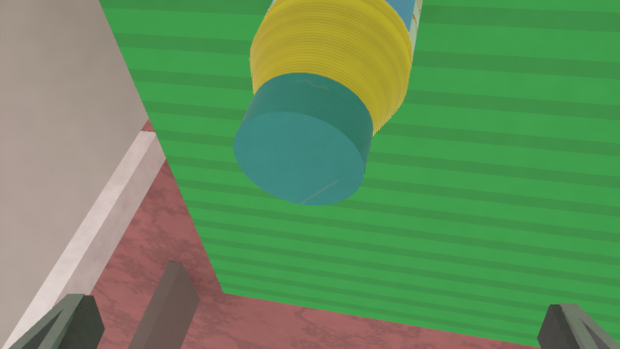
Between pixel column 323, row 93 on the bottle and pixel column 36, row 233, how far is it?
roughly 15.9 inches
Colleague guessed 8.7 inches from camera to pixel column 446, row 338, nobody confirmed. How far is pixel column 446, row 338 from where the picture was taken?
roughly 76.6 inches
